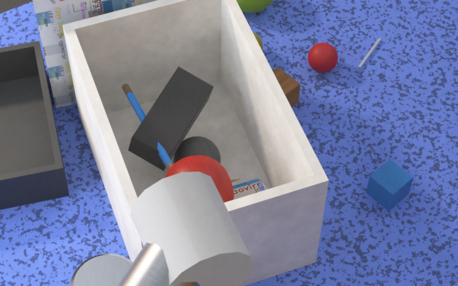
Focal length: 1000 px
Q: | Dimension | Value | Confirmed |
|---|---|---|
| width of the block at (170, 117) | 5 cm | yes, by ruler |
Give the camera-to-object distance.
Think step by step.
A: True span = 5.0 cm, as given
Opposite edges: (152, 106), (189, 130)
Span in the image = √((189 - 152)² + (130 - 106)²) = 44 px
Distance = focal length × true span / span in the image = 1000 × 5.0 / 44 = 113.6 cm
